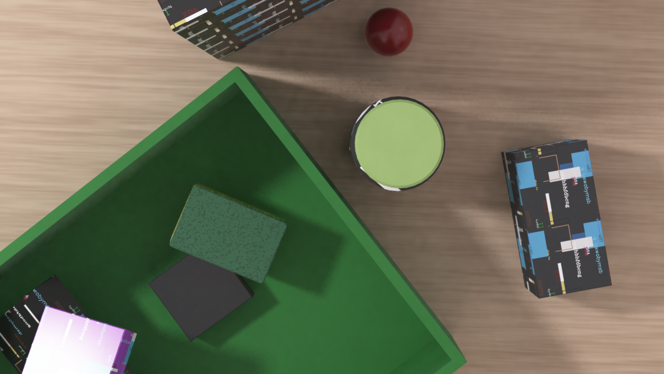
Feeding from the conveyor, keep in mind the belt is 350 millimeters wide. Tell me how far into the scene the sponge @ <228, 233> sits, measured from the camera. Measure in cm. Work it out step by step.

Actual span: about 8.6 cm
Endpoints: (181, 213), (275, 253)
Span in the image = sqrt((275 - 181)^2 + (253 - 213)^2) = 102 px
Focal length: about 1180 px
Depth = focal length * actual span / span in the image = 1180 * 8.6 / 102 = 99.5 cm
